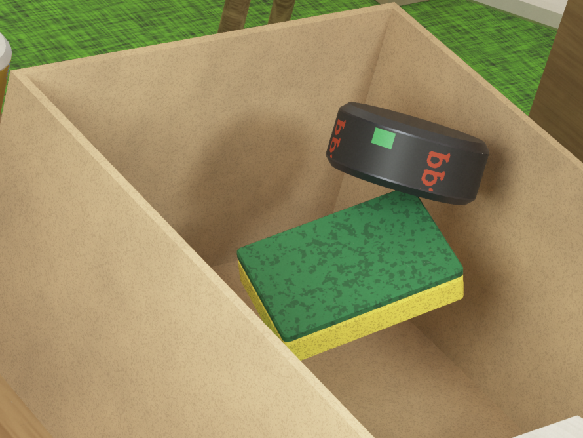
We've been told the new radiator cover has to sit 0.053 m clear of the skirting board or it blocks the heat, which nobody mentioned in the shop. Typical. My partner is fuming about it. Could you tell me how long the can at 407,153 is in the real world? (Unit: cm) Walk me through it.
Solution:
Distance from the camera ≈ 124.8 cm
Endpoints: (332, 131), (482, 176)
Apparent span = sqrt((482 - 332)^2 + (176 - 131)^2) = 157 px
Focal length ≈ 2330 px
True span = distance from the camera * apparent span / focal length = 124.8 * 157 / 2330 = 8.4 cm
